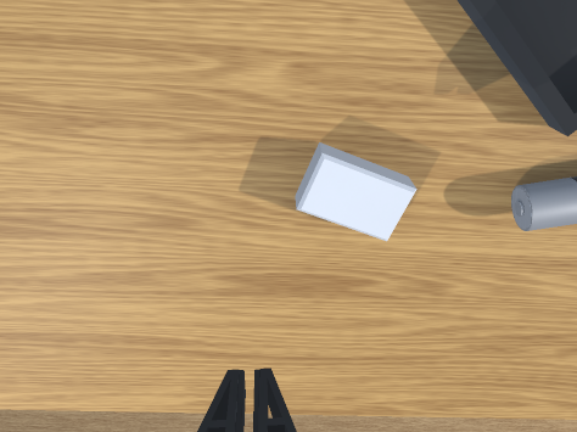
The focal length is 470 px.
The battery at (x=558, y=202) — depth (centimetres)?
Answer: 20.1 centimetres
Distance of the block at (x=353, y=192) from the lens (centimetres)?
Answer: 19.9 centimetres
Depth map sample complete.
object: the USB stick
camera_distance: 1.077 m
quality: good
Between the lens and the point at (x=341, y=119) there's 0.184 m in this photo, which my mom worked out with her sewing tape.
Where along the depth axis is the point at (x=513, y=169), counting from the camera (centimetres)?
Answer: 19.6 centimetres
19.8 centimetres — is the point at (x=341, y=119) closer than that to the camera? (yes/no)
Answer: Yes
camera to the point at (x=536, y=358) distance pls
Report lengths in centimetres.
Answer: 24.4 centimetres
